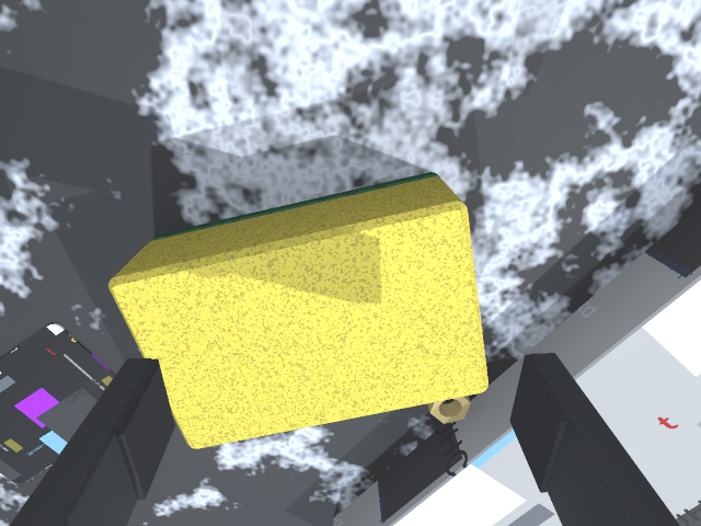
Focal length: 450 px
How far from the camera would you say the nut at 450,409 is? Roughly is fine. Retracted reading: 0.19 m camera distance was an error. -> 0.21 m
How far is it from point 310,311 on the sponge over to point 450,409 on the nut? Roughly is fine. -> 0.1 m
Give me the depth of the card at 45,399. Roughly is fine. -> 0.2 m
